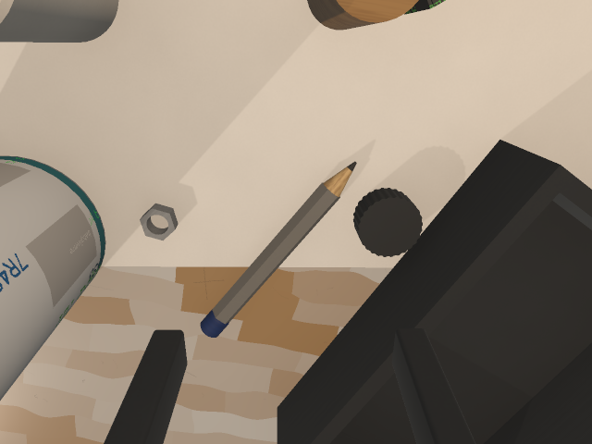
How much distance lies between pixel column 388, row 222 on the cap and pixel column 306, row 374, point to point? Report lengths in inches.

approx. 3.6 inches

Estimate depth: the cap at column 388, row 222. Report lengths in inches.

approx. 7.1 inches

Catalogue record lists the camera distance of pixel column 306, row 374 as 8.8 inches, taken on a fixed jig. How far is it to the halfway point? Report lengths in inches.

4.4 inches

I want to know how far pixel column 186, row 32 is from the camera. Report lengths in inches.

approx. 6.4 inches

